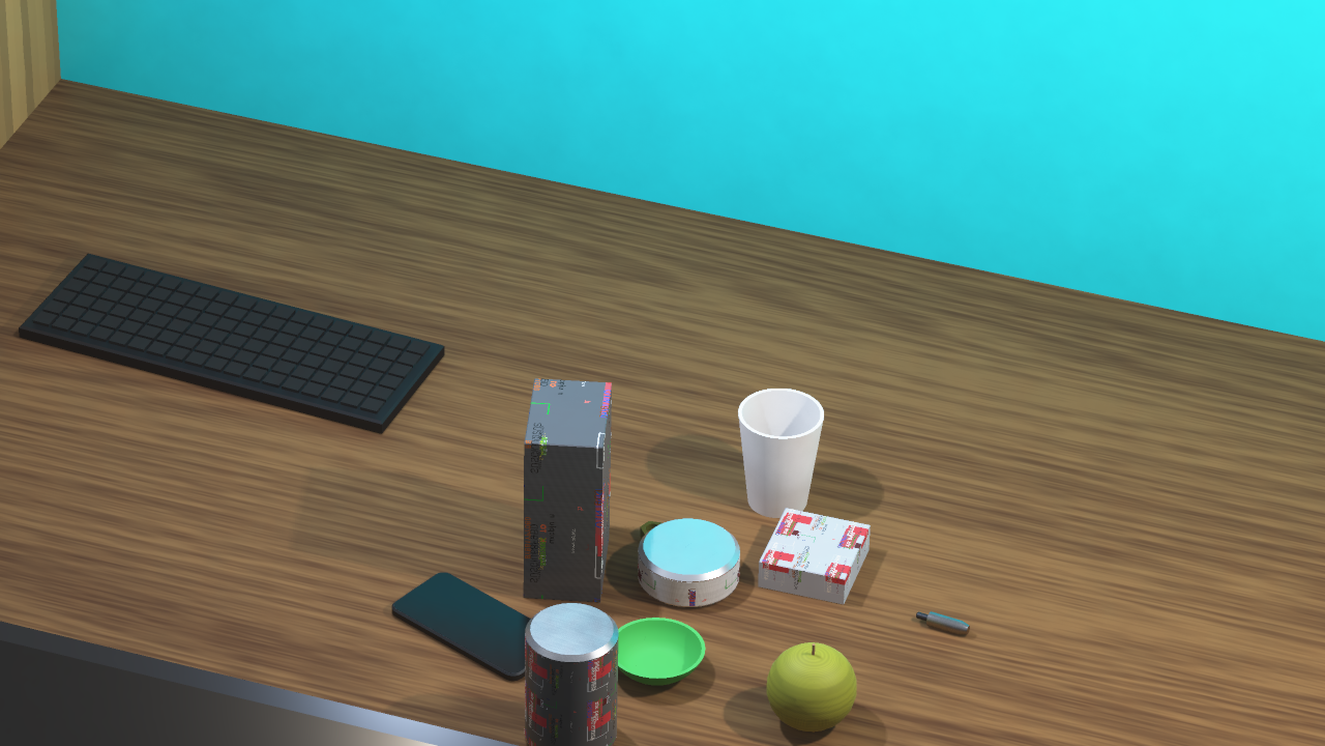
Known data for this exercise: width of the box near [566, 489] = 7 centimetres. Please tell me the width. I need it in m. 0.07
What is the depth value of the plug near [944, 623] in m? 3.98
